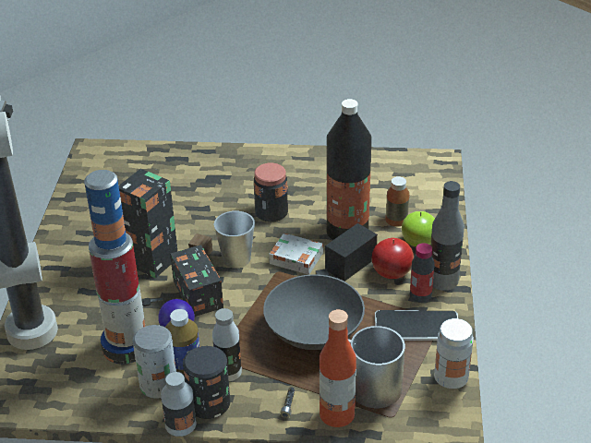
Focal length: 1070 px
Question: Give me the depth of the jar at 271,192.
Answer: About 2.19 m.

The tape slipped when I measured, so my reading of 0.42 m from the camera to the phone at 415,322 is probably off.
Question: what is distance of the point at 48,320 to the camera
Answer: About 1.98 m.

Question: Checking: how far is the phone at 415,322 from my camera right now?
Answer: About 1.99 m.

